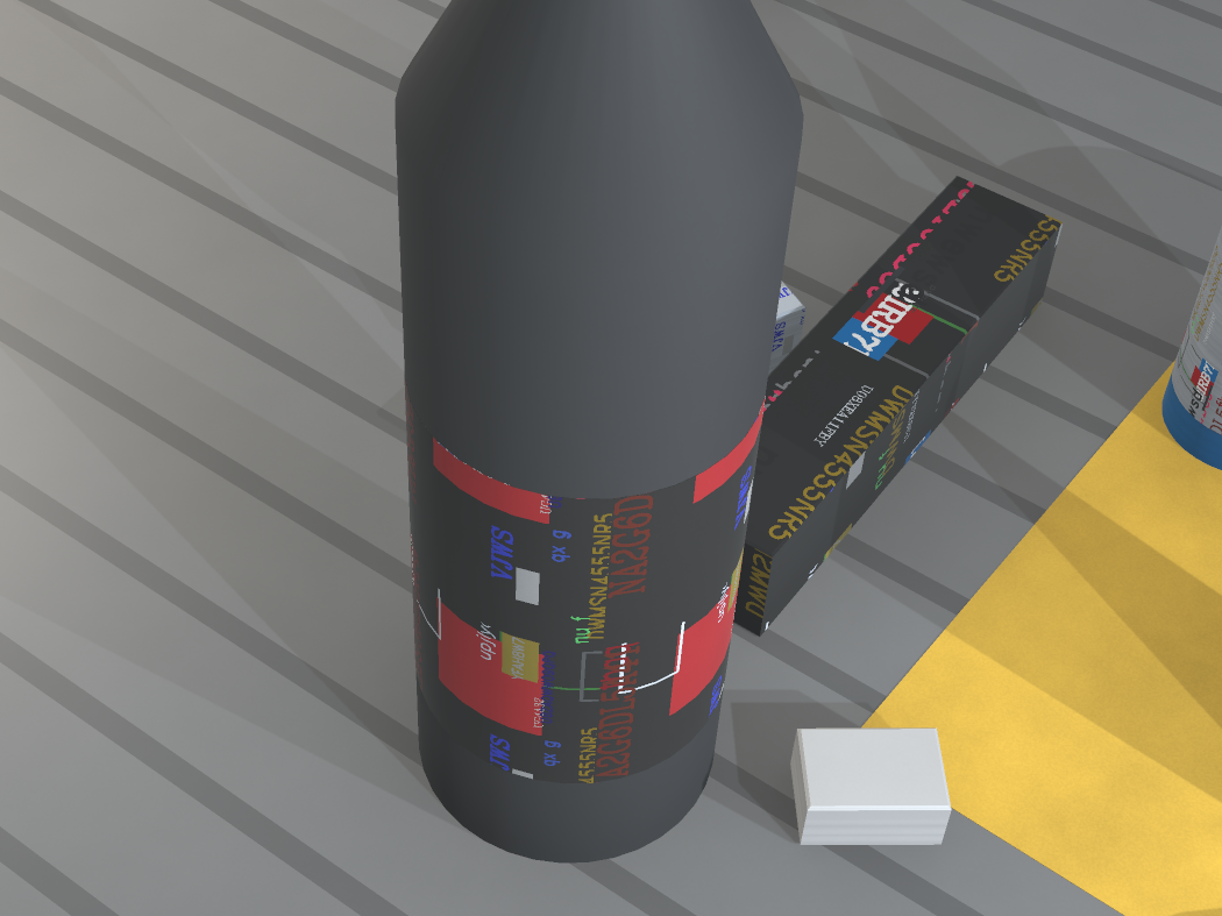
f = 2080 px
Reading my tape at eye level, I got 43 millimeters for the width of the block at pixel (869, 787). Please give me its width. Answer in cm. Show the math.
Actual span: about 4.3 cm (your figure)
There's nothing to calculate: the width is 4.3 cm.
